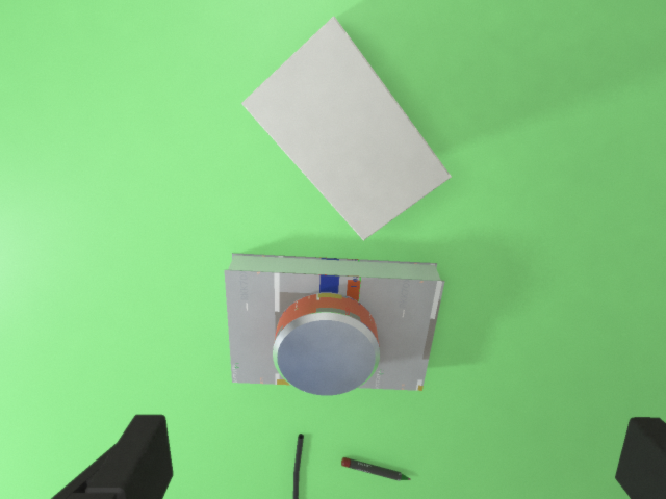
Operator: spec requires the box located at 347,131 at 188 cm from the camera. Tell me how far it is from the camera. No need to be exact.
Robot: 22 cm
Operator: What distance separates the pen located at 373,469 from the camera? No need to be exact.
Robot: 49 cm
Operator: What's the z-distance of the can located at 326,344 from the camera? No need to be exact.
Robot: 33 cm
